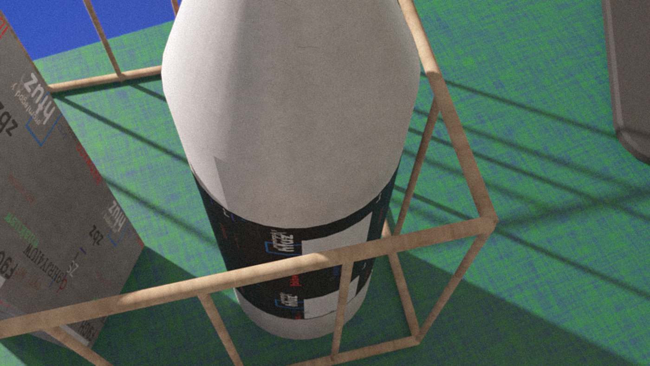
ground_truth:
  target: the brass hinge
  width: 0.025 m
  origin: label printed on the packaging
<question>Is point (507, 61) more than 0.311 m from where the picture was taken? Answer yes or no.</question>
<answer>yes</answer>
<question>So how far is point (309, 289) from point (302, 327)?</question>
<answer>I get 0.061 m.</answer>
